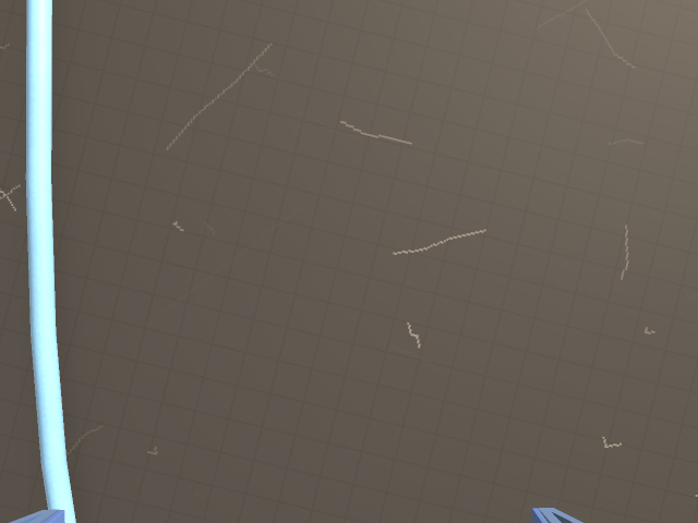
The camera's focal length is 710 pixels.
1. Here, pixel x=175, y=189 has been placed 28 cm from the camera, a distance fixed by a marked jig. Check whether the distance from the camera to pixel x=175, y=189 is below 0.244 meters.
No
